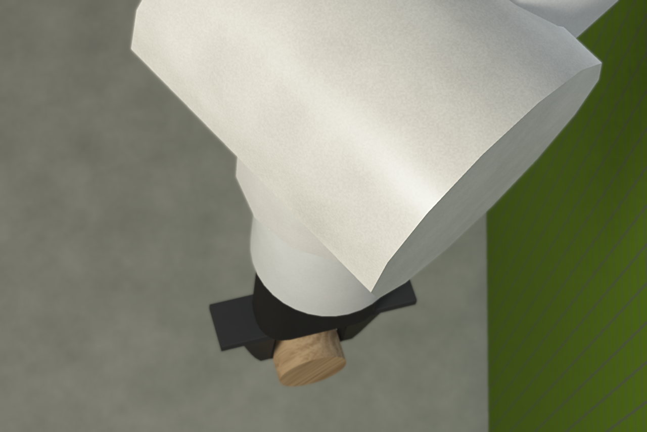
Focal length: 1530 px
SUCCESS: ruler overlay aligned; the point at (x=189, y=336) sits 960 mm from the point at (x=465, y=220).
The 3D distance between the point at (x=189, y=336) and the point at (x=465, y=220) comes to 960 mm.
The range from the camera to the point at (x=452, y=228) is 382 mm.
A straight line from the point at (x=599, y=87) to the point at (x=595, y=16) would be 490 mm long.
